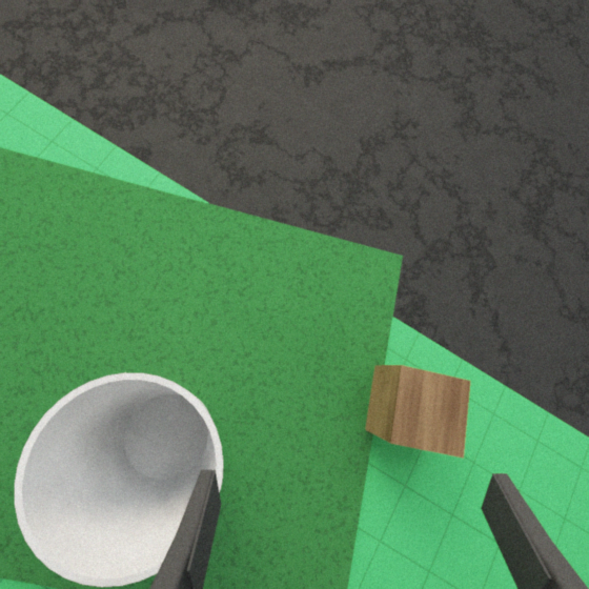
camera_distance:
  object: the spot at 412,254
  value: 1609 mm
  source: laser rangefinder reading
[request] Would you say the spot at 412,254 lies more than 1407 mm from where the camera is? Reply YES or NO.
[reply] YES
